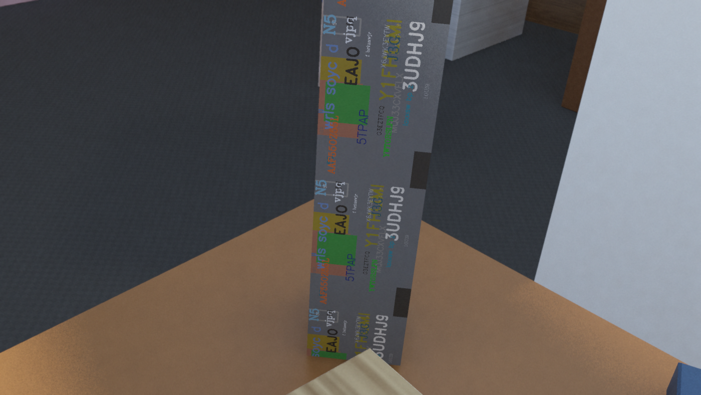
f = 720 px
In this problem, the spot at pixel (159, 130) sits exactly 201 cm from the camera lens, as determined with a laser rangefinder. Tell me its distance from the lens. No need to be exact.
201 cm
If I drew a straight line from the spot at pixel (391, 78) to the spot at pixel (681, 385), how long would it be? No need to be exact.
17 cm
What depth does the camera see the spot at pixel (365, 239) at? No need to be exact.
27 cm
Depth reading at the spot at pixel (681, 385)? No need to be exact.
28 cm
